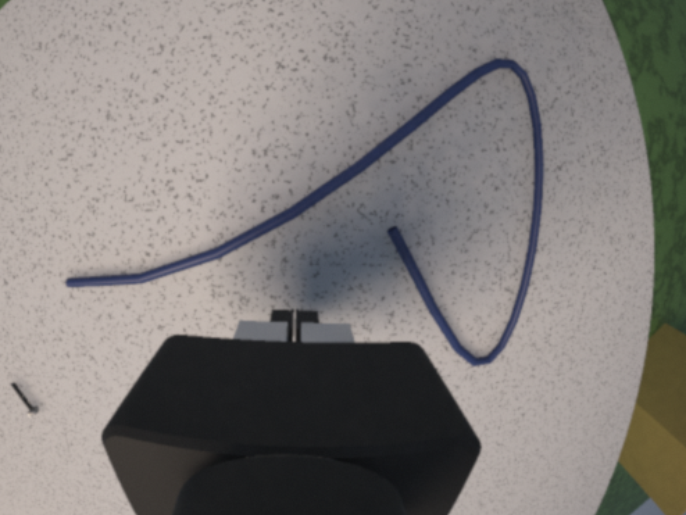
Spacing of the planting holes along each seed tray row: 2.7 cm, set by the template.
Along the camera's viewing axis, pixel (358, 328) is 18.6 cm out.
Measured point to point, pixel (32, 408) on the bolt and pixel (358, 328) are 26 cm apart.
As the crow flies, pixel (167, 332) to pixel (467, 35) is 23.2 cm.
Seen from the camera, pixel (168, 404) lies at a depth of 6.7 cm.
